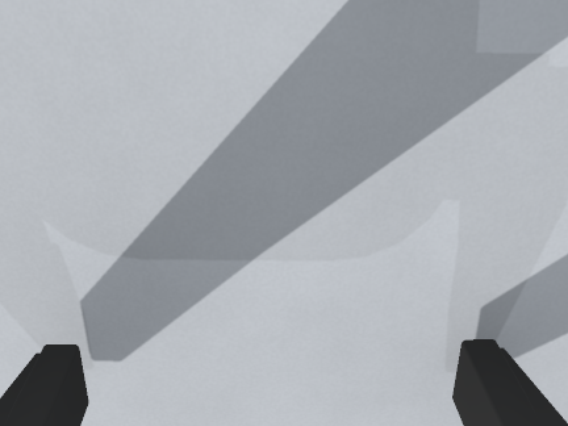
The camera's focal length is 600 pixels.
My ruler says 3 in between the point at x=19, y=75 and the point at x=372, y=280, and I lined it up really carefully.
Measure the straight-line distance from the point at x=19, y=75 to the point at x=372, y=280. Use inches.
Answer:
I get 3 in.
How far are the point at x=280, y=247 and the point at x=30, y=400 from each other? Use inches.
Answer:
Straight line: 2 in.
